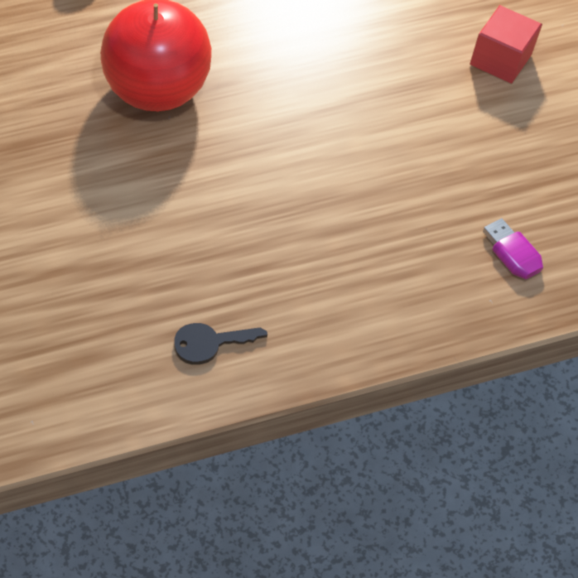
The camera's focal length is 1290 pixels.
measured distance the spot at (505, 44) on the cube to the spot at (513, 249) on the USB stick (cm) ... 12.9
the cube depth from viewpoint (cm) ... 73.3
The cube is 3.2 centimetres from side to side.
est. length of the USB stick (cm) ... 3.7
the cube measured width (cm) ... 3.2
